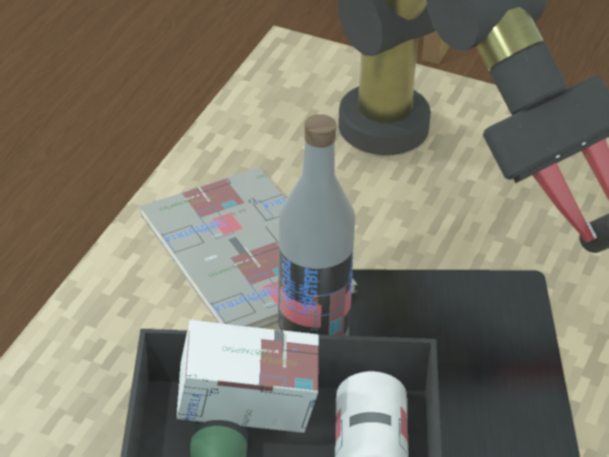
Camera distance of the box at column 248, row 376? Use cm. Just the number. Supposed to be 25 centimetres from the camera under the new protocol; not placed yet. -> 143
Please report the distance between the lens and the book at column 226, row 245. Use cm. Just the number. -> 173
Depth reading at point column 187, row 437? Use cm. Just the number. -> 153
